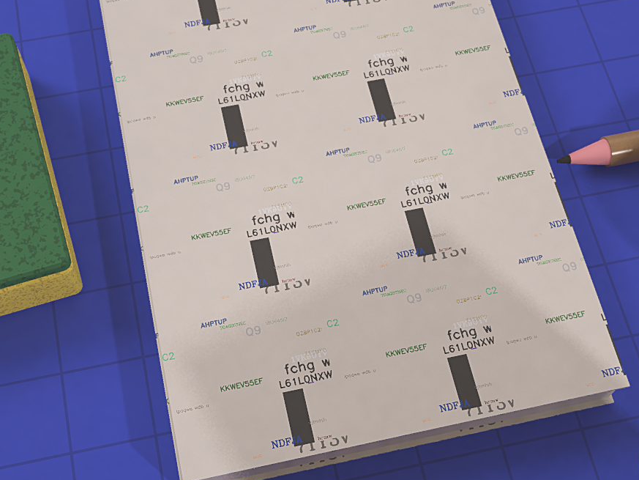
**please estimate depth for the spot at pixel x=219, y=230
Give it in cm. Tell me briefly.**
Somewhere near 37.1 cm.

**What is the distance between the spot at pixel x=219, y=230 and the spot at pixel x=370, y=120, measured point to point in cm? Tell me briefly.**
Somewhere around 7.3 cm.

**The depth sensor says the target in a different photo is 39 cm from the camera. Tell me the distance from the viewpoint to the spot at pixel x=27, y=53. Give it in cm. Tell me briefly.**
Approximately 42.6 cm.

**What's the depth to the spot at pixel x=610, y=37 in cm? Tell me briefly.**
Estimated at 43.6 cm.

